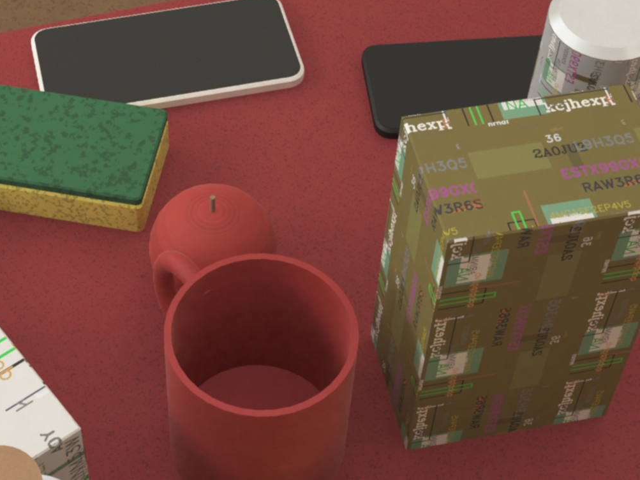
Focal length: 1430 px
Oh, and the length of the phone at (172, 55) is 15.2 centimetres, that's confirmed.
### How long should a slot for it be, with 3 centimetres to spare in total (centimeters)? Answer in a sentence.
It works out to 18.2 centimetres.

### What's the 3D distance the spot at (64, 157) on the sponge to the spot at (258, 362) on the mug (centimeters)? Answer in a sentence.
Measured in 3D, the distance from the spot at (64, 157) on the sponge to the spot at (258, 362) on the mug is 15.4 centimetres.

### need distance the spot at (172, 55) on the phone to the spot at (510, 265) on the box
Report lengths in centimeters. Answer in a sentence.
Going straight from the spot at (172, 55) on the phone to the spot at (510, 265) on the box covers 32 centimetres.

